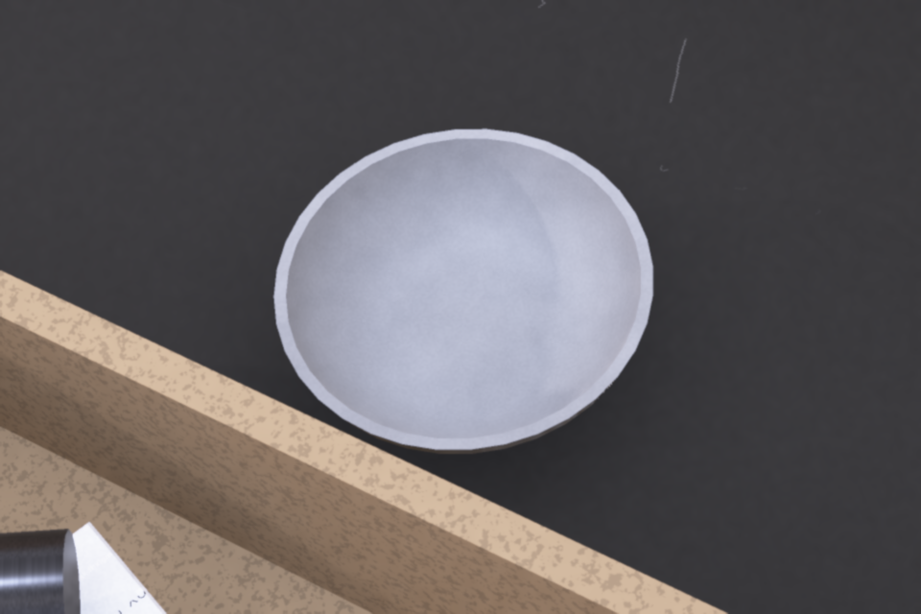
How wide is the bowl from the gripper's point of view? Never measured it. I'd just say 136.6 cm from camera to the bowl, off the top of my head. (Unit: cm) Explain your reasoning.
Distance ≈ 51.4 cm
Opposite edges: (274, 291), (652, 291)
Size in pixels = 652 − 274 = 378 px
Focal length ≈ 2070 px
Actual size = distance × size in pixels / focal length = 51.4 × 378 / 2070 = 9.4 cm
